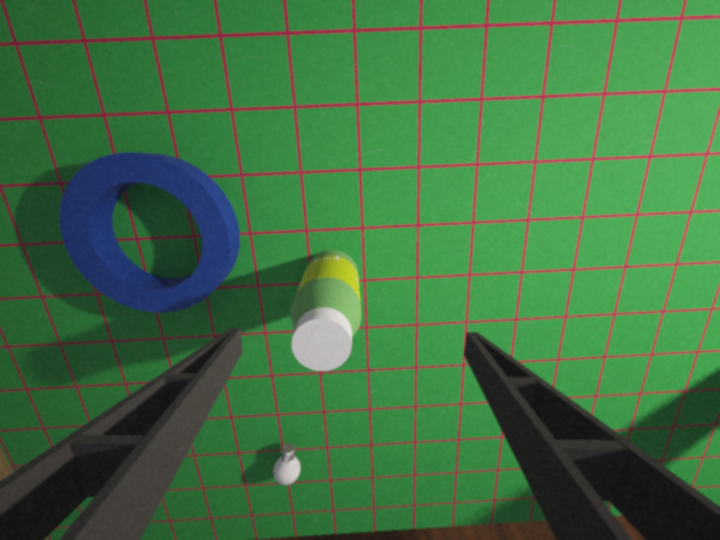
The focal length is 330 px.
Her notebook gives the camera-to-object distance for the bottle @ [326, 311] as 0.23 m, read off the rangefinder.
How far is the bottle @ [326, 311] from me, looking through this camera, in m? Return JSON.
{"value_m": 0.23}

